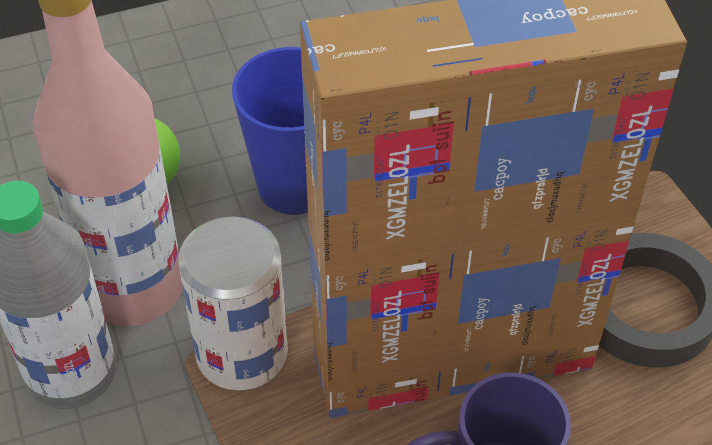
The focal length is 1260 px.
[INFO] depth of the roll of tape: 88.3 centimeters
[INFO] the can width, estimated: 6.4 centimeters
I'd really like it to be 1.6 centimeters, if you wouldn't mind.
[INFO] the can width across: 6.4 centimeters
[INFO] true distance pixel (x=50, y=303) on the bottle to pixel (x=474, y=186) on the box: 27.8 centimeters
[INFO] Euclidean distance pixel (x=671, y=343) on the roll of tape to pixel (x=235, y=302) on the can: 31.3 centimeters
